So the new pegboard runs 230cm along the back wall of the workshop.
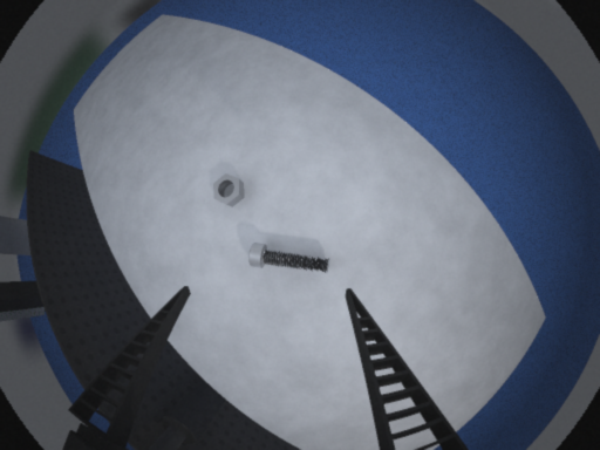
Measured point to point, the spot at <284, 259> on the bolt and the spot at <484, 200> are 120cm apart.
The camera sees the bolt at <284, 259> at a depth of 25.2cm.
